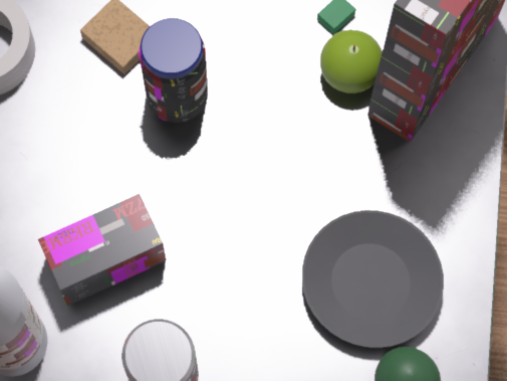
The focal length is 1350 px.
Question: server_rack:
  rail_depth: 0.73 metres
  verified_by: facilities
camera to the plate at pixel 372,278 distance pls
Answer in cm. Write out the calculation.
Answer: Real size ≈ 14.9 cm
Opposite edges: (301, 278), (443, 278)
Size in the image = 443 - 301 = 142 px
Distance from the camera = focal length * real size / size in the image = 1350 * 14.9 / 142 = 141.7 cm
